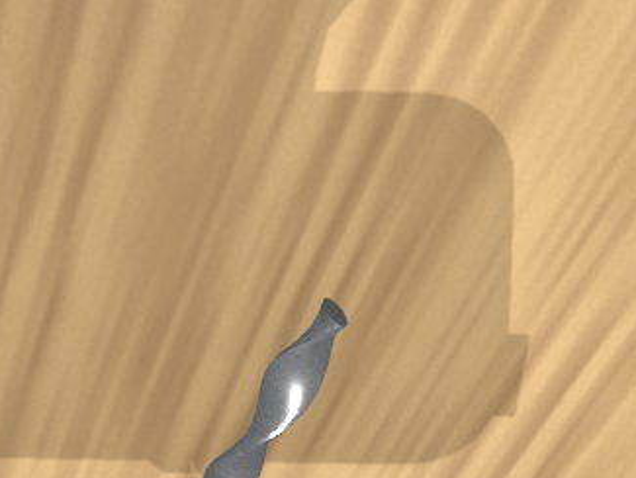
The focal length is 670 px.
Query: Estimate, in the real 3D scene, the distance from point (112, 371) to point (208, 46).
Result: 5.5 cm
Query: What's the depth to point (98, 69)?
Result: 9.5 cm
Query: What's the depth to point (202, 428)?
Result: 11.6 cm
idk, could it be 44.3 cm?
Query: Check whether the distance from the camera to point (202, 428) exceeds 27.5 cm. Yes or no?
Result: No
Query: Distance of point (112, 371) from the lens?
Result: 11 cm
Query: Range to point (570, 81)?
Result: 10.2 cm
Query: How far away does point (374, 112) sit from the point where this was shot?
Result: 10.1 cm
